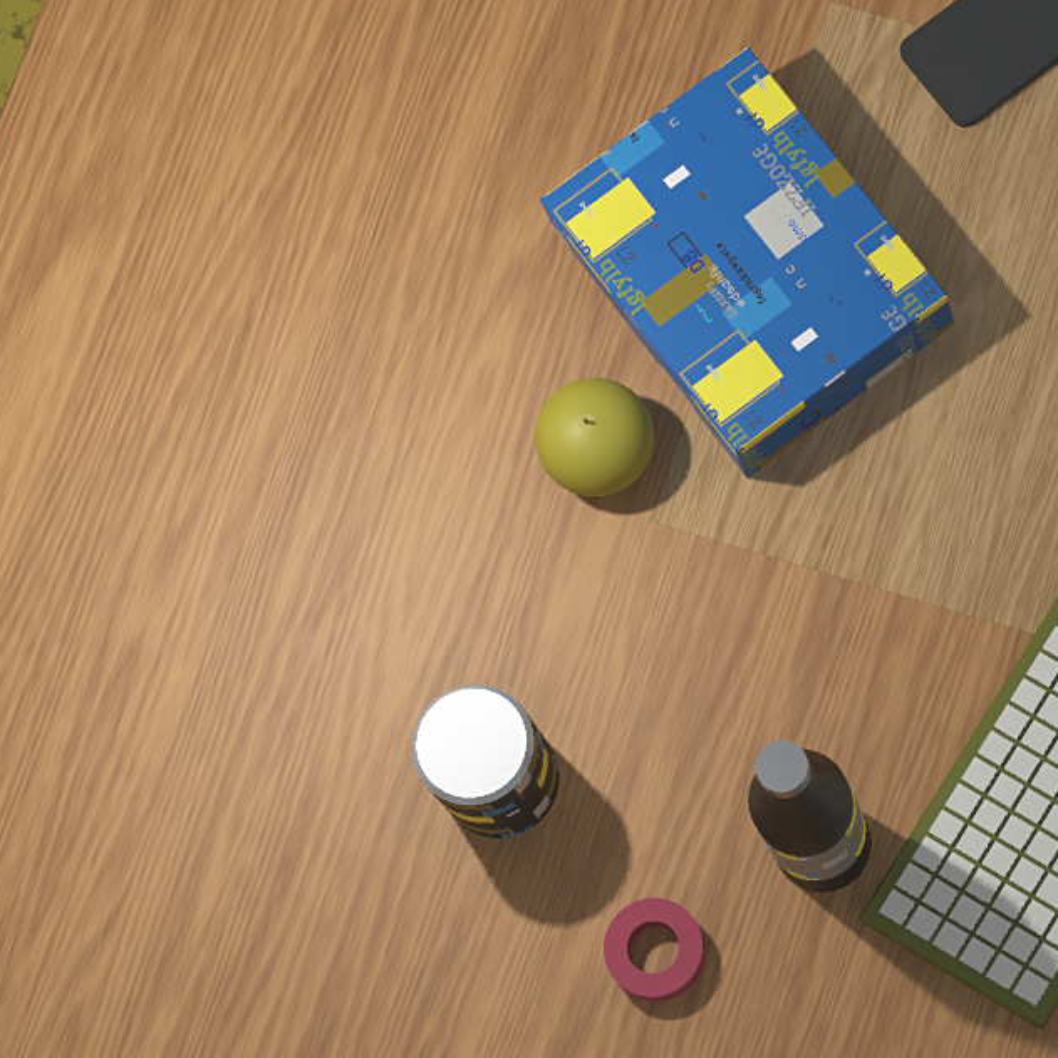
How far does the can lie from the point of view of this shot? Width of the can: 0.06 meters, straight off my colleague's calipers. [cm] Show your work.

Real span = 6.0 cm (given)
Opposite edges: (438, 799), (534, 722)
Apparent span = √((534 - 438)² + (799 - 722)²) = 123 px
Focal length ≈ 5030 px
Distance from the camera = focal length × real span / apparent span = 5030 × 6.0 / 123 = 245.4 cm
